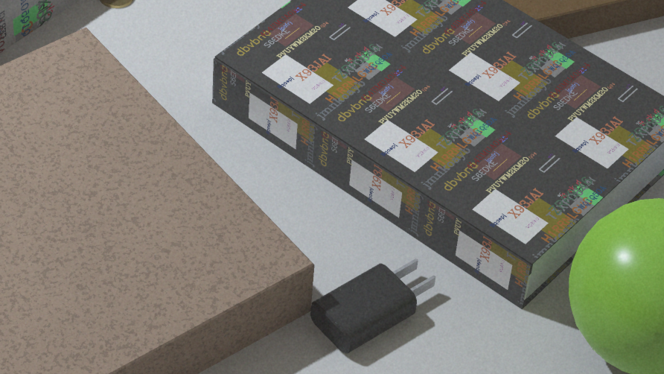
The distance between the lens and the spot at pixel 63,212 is 96 centimeters.
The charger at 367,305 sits 96 centimeters from the camera.
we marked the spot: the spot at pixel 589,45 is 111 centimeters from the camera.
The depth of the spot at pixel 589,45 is 111 centimeters.
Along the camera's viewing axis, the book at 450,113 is 102 centimeters out.
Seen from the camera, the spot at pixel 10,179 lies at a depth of 97 centimeters.
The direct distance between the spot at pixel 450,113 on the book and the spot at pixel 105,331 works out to 21 centimeters.
